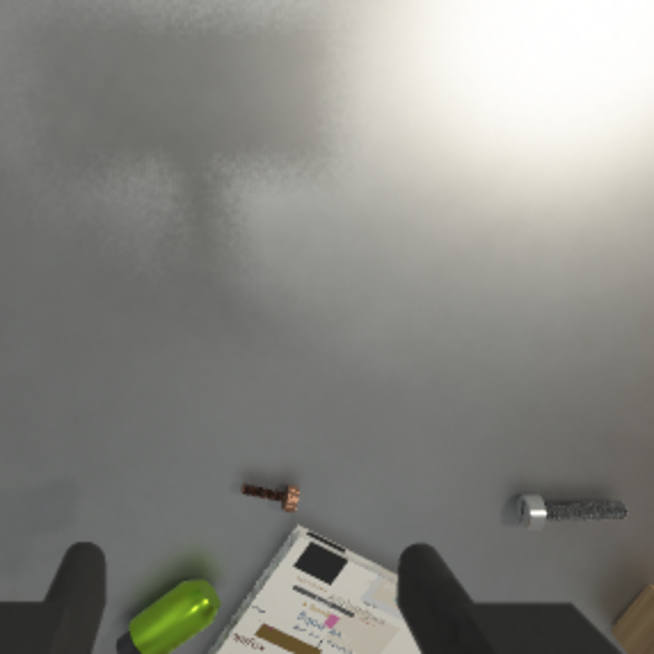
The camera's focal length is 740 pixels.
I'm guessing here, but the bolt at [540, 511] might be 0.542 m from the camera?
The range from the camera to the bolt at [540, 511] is 0.332 m.
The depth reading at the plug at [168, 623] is 0.314 m.
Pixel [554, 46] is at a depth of 0.294 m.
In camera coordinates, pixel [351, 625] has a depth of 0.341 m.
